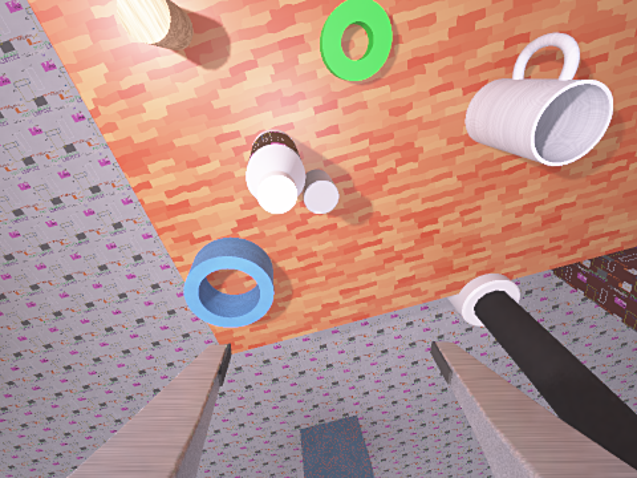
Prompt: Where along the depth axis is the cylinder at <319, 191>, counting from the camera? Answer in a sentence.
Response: Measured from the camera, the cylinder at <319, 191> is 33.8 cm away.

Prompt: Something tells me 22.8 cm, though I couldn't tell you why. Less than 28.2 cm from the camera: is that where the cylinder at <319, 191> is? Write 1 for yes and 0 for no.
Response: 0

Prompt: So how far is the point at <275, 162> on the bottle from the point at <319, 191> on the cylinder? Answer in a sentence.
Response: The segment joining the point at <275, 162> on the bottle and the point at <319, 191> on the cylinder has a length of 10 cm.

